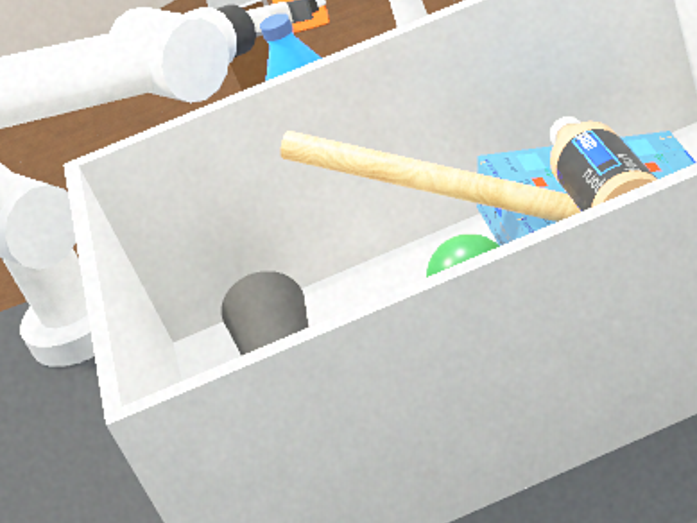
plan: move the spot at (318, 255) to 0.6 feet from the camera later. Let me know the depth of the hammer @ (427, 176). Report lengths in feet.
4.5 feet.
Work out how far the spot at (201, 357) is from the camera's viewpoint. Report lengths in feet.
5.1 feet.
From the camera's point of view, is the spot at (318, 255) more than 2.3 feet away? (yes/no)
Yes.
